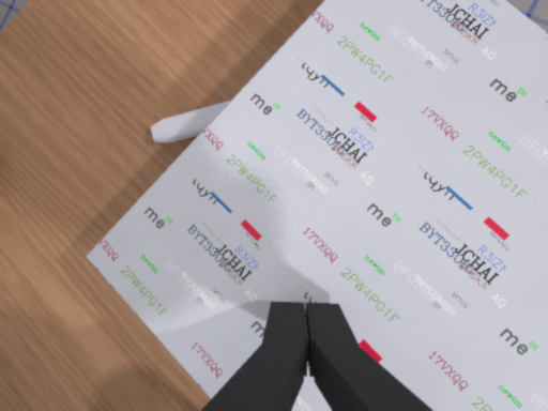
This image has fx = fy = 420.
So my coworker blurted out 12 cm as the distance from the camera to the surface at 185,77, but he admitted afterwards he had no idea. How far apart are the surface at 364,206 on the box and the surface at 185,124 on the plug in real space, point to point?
9.3 cm

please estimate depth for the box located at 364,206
14.2 cm

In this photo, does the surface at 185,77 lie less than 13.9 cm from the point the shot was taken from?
no

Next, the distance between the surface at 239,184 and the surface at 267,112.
2.8 cm

